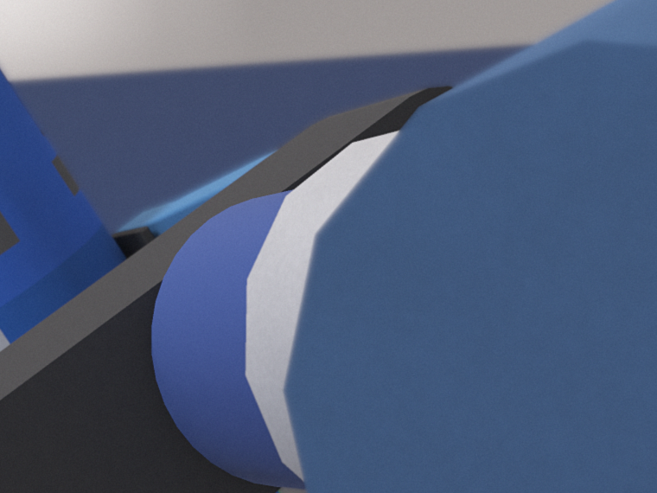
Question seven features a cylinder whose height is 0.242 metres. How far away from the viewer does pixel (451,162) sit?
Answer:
0.157 metres.
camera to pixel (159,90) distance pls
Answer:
4.989 metres.
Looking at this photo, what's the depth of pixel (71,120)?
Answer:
4.704 metres.
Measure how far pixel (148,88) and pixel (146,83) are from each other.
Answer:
0.061 metres.
